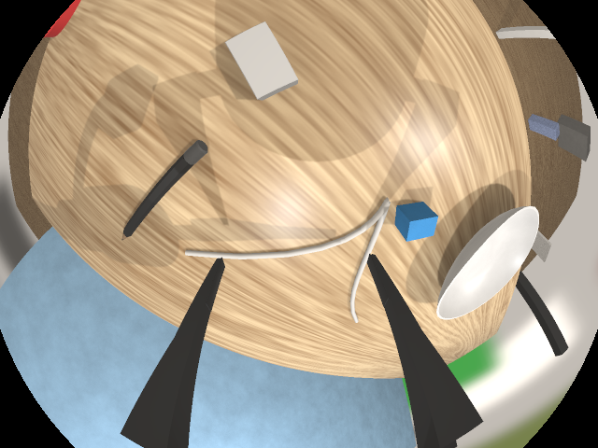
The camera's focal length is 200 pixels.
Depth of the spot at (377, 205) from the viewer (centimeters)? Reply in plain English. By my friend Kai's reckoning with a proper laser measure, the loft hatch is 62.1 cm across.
14.1 centimetres, roughly.

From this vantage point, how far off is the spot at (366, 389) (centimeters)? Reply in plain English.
It's roughly 65.4 centimetres from the lens.

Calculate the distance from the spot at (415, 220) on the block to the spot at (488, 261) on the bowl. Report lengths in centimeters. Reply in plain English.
Approximately 21 centimetres.

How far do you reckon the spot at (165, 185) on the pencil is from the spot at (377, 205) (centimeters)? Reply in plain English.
About 15.6 centimetres apart.

